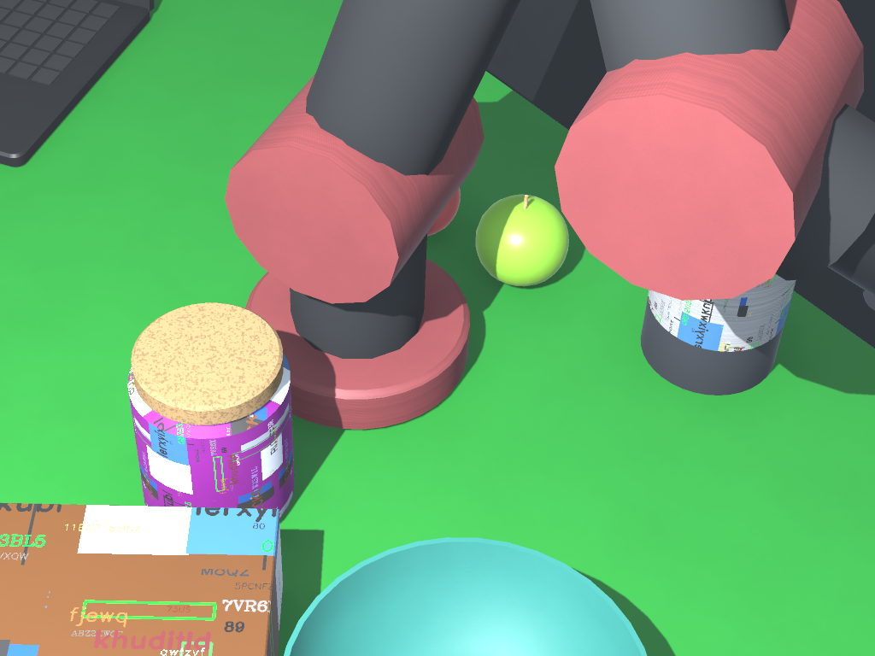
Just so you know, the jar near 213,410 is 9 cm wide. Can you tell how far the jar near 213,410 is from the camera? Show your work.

Real span = 9.0 cm (your figure)
Edge pixels: (132, 415), (291, 409)
Span in the image = √((291 - 132)² + (415 - 409)²) = 159 px
Focal length ≈ 1630 px
Distance from the camera = focal length × real span / span in the image = 1630 × 9.0 / 159 = 92.3 cm
